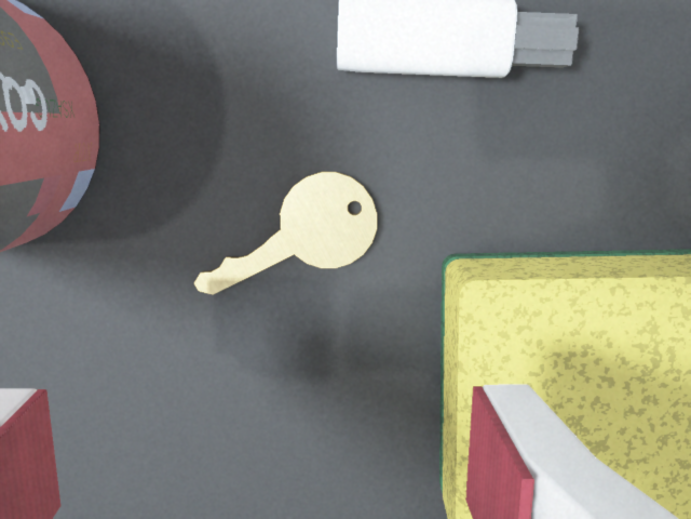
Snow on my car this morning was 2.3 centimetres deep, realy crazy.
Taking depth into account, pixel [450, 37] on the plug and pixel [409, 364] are 8.8 centimetres apart.
